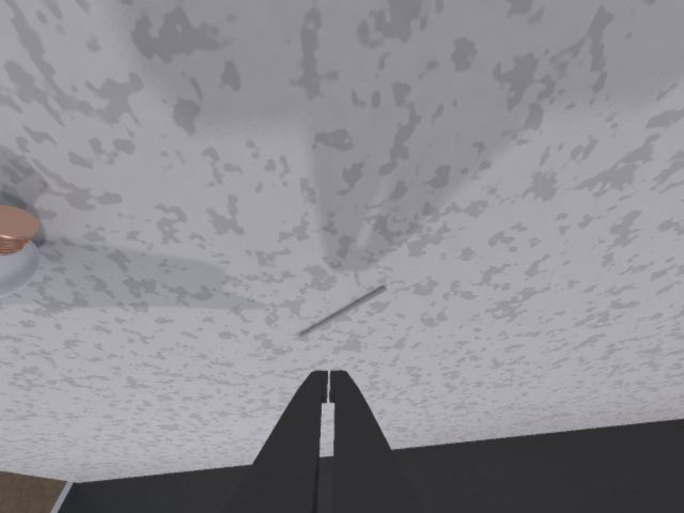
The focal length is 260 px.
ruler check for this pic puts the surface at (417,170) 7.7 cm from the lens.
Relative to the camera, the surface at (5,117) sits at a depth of 6.2 cm.
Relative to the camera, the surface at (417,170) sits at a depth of 7.7 cm.
